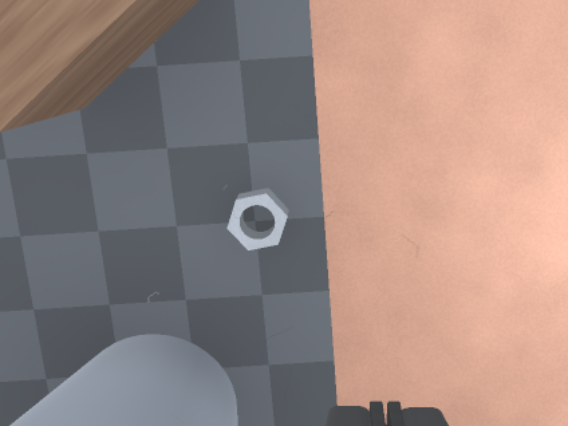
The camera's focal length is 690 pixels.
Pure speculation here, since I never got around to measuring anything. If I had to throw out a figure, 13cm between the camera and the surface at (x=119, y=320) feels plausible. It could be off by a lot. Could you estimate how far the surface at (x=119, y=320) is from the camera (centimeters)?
22.6 centimeters.
